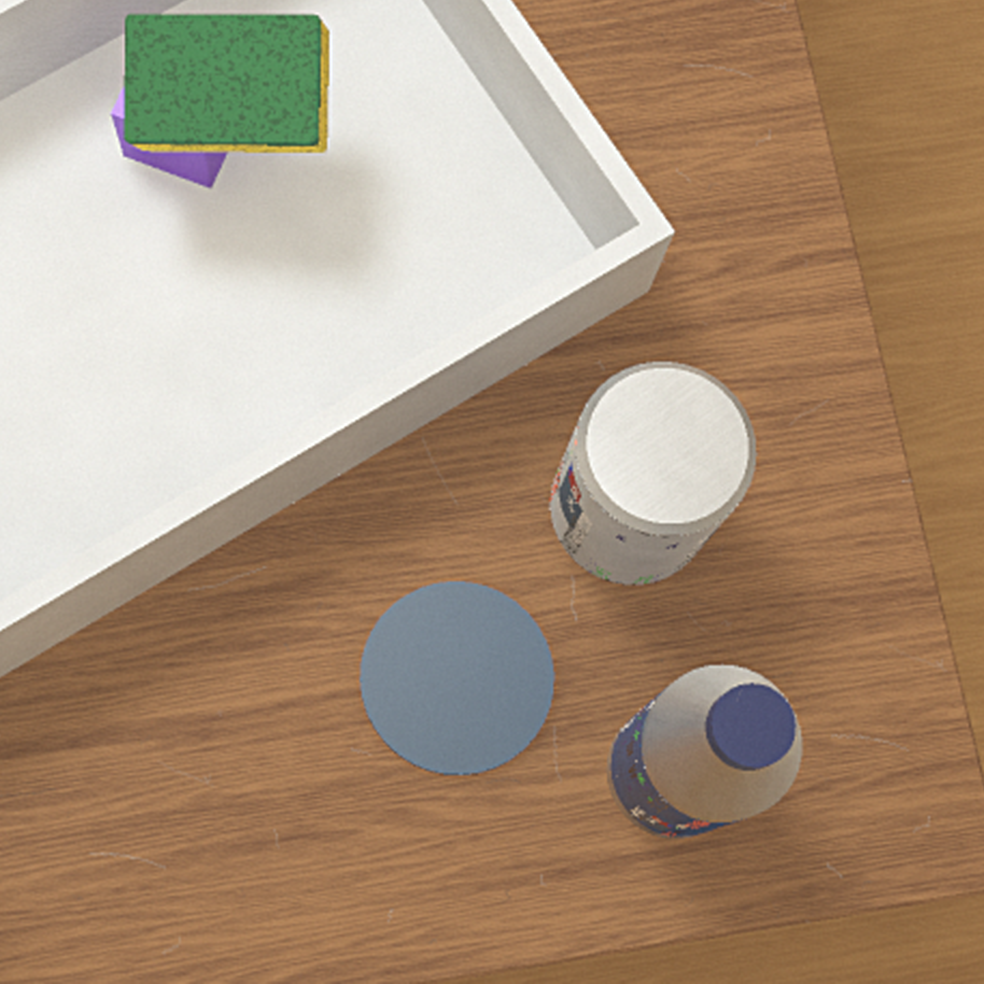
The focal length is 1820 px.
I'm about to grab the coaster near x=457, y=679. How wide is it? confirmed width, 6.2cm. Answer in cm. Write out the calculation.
Real size = 6.2 cm (given)
No estimate is needed, so the answer is 6.2 cm.
